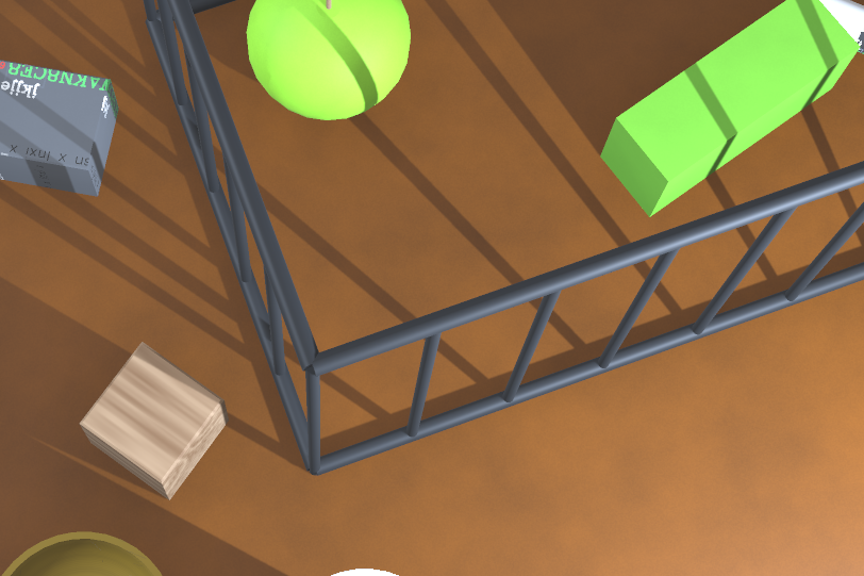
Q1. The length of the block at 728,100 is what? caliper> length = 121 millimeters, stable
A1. 121 millimeters

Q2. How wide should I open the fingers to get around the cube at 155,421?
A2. 52 millimeters

